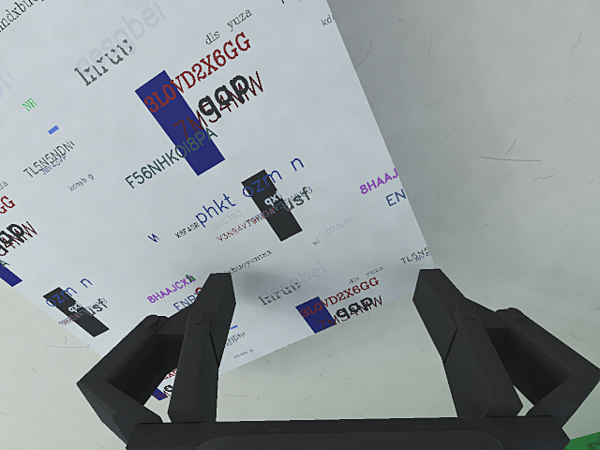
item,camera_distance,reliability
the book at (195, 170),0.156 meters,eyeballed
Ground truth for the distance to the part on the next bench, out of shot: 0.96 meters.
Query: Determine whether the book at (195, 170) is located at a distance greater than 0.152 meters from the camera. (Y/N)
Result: N
